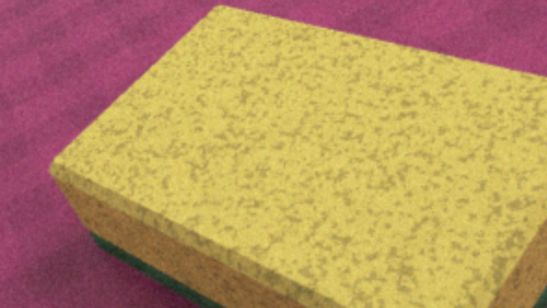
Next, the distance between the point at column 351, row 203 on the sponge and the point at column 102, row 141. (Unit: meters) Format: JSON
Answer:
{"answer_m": 0.055}
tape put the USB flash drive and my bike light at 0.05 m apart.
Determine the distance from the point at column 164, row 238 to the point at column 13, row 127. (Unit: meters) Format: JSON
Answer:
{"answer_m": 0.098}
